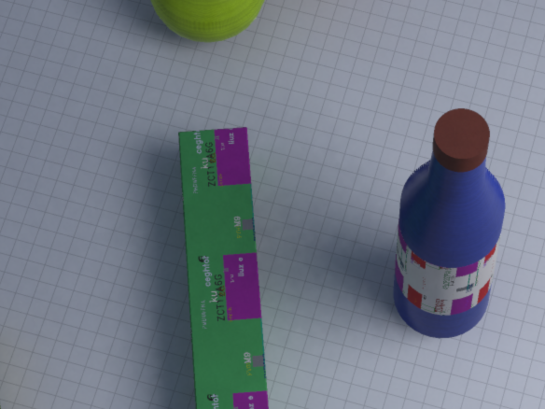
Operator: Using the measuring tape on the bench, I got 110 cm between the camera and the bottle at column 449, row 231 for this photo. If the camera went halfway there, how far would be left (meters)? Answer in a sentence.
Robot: Going by the figure you gave, it's 0.55 m.
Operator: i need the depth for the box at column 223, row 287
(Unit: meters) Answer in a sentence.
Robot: The camera is 1.2 m from the box at column 223, row 287.
